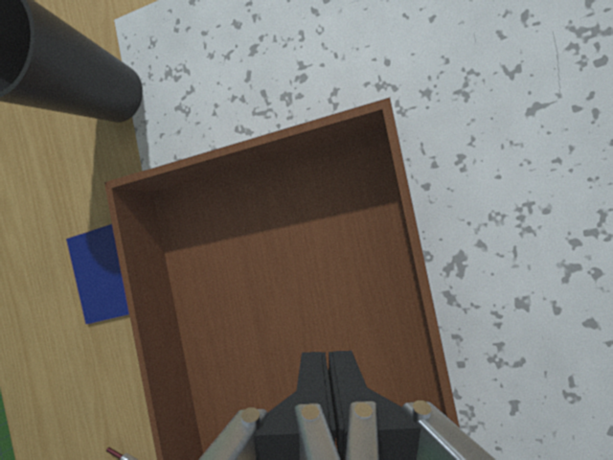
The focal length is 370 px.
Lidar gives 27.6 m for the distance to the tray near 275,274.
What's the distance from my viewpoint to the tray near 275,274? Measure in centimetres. Roughly 27.6 cm. The 27.6 m figure must have the wrong number or unit.
